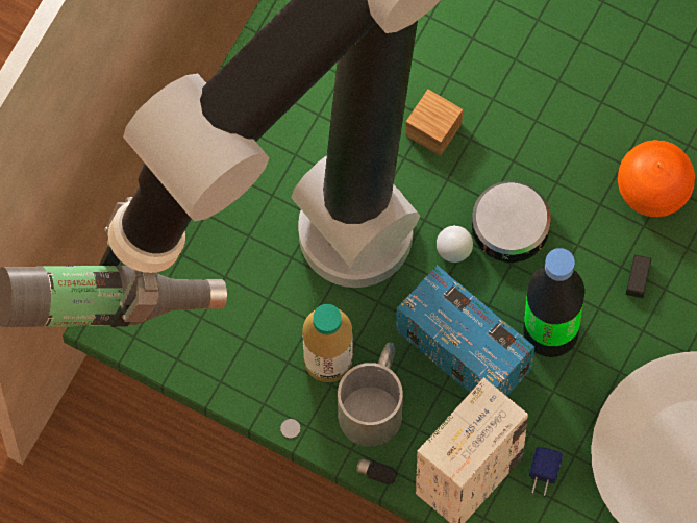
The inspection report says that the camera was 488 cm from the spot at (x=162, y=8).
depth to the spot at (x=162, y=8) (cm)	488
